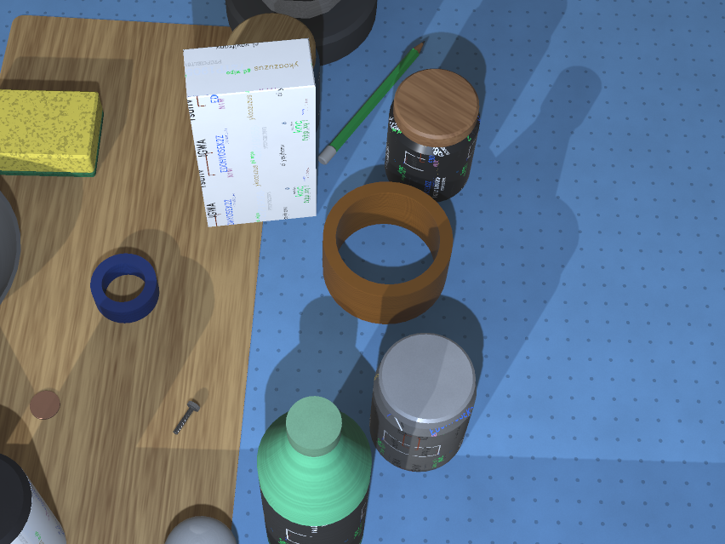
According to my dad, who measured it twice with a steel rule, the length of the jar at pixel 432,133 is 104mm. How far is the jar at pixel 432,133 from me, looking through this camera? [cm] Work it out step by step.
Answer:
Physical size ≈ 10.4 cm (from the question)
Endpoints: (420, 189), (444, 69)
Apparent size = √((444 − 420)² + (189 − 69)²) = 122 px
Focal length ≈ 1230 px
Depth = focal length × physical size / apparent size = 1230 × 10.4 / 122 = 104.9 cm
